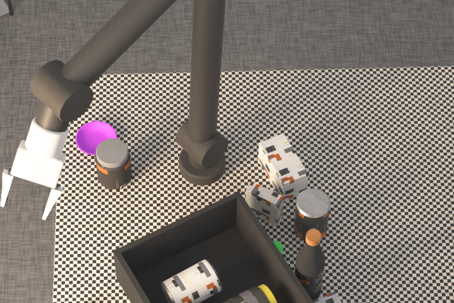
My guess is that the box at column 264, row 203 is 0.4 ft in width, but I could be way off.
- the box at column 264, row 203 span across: 0.3 ft.
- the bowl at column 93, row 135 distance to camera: 10 ft.
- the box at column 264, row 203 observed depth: 9.4 ft.
